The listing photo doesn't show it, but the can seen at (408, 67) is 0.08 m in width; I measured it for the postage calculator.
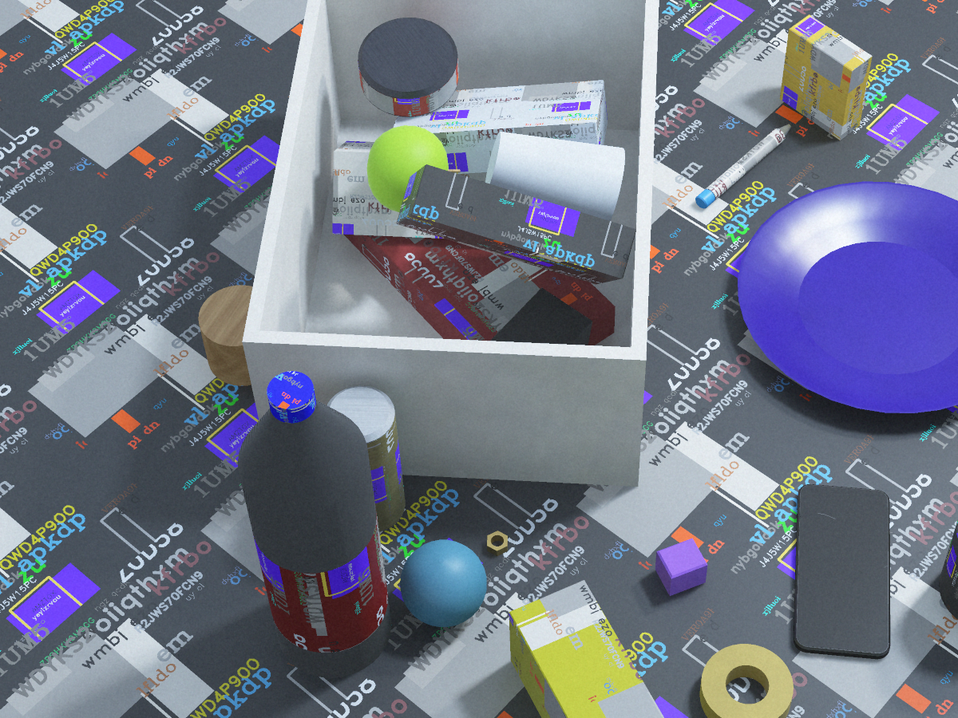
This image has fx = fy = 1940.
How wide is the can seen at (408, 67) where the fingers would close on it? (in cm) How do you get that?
True size = 8.0 cm (given)
There's nothing to calculate: the width is 8.0 cm.
